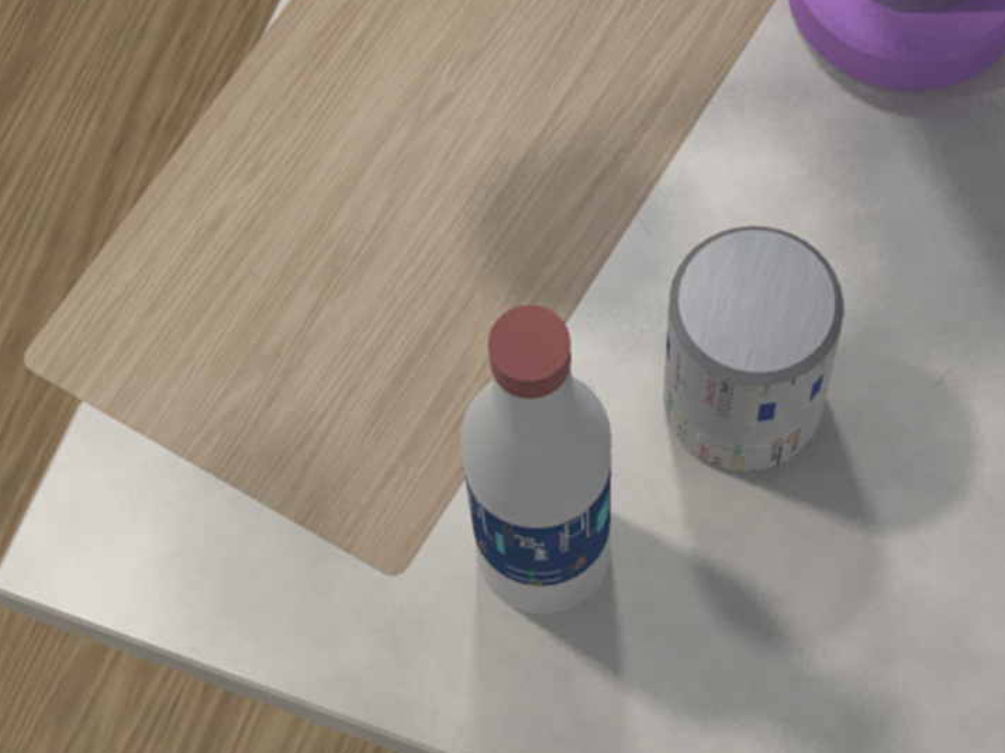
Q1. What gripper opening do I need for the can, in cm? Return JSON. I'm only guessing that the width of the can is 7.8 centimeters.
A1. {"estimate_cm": 7.1}

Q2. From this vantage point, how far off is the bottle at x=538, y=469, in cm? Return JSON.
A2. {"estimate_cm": 91.1}

